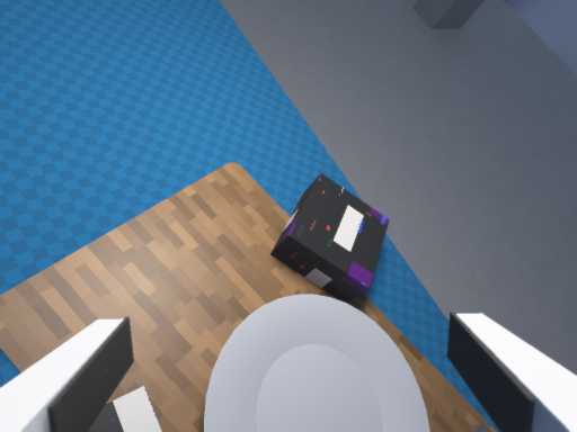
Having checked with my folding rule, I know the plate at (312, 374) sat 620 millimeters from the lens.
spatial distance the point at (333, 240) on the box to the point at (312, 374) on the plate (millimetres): 215
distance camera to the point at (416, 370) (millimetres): 714
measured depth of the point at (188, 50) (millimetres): 892
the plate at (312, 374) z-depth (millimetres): 620
